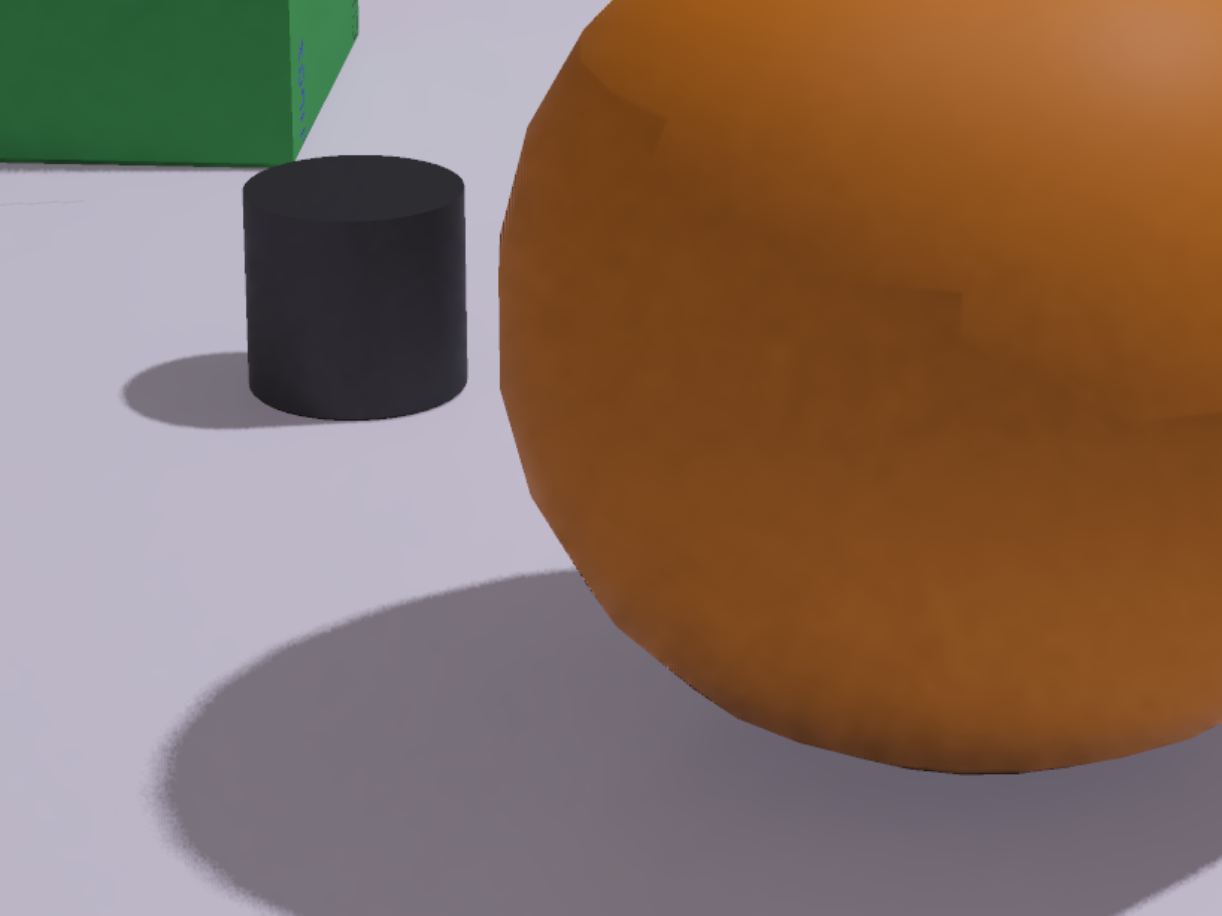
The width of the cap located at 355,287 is 2.1 cm.
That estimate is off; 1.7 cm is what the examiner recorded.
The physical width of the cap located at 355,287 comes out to 1.7 cm.
